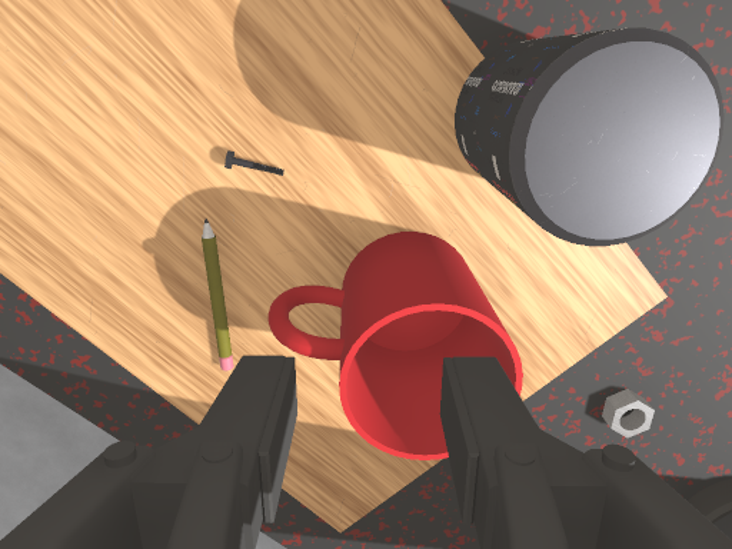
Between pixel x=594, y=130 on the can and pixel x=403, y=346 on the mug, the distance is 0.184 m.
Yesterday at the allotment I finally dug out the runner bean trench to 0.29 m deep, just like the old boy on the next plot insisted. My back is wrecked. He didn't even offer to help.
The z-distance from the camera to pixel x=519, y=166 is 0.181 m.
